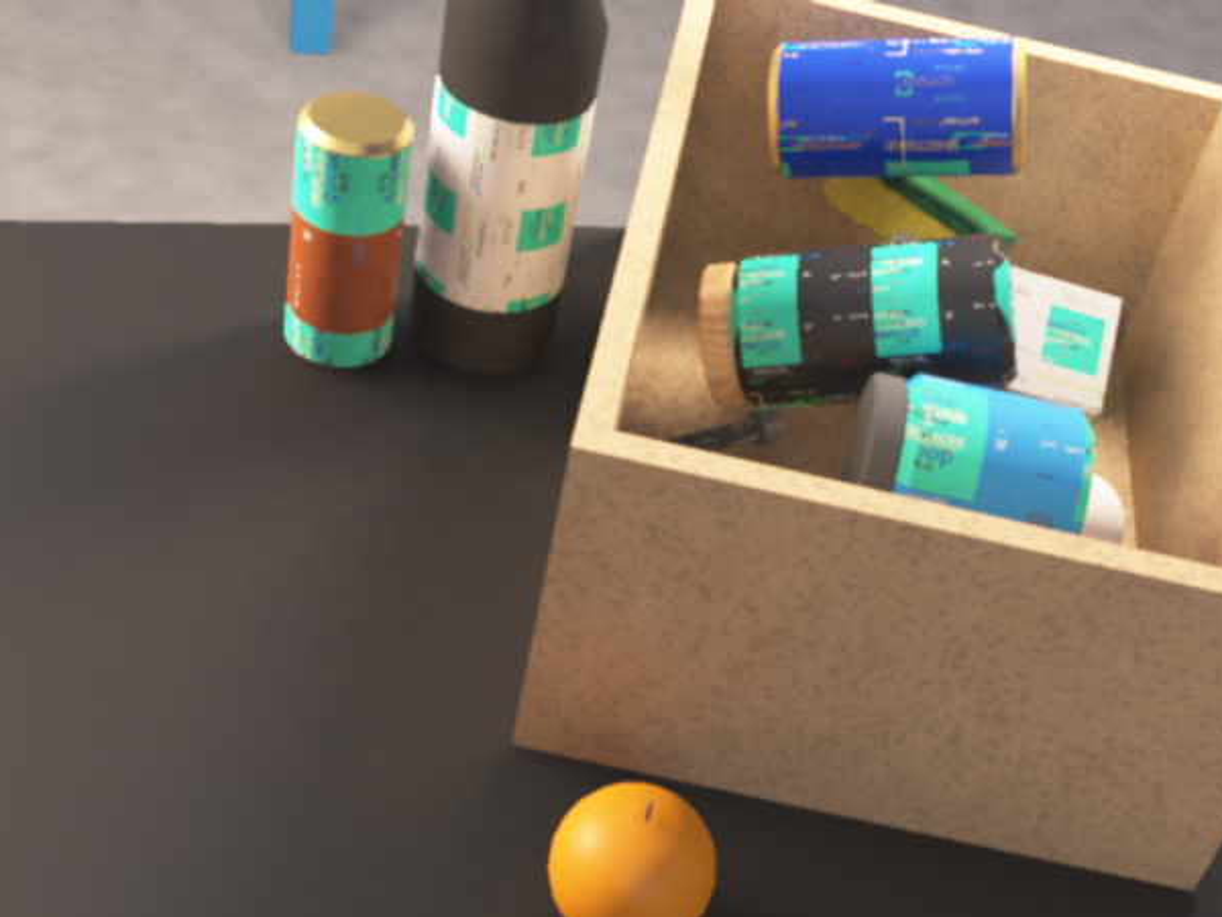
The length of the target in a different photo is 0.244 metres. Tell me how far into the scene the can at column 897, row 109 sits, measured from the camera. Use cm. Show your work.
Real size ≈ 12.1 cm
Edge pixels: (768, 111), (1023, 105)
Size in the image = √((1023 − 768)² + (111 − 105)²) = 255 px
Focal length ≈ 1910 px
Distance from the camera = focal length × real size / size in the image = 1910 × 12.1 / 255 = 90.6 cm
